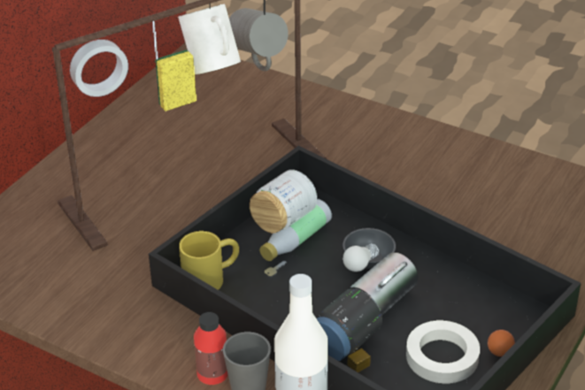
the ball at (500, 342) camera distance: 1.97 m
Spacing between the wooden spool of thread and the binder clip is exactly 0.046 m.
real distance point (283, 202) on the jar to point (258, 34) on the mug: 0.33 m
